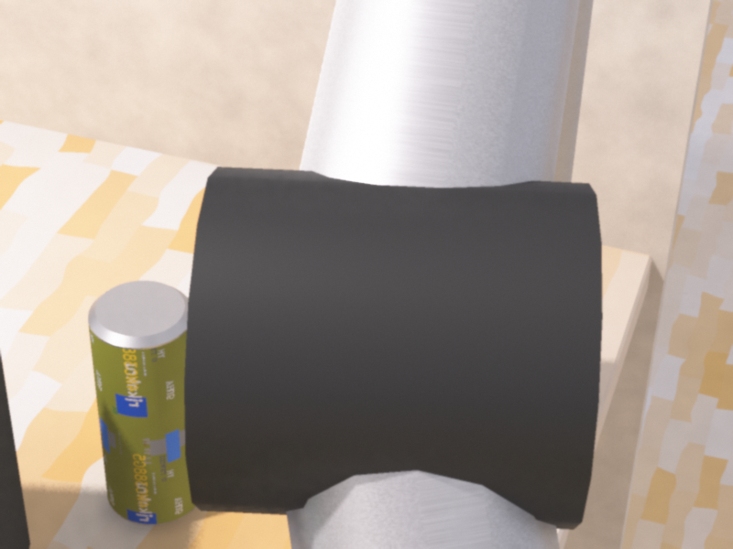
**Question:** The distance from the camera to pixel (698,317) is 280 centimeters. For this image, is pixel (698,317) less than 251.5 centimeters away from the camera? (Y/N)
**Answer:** N

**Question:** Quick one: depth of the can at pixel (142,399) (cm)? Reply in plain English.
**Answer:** 106 centimeters.

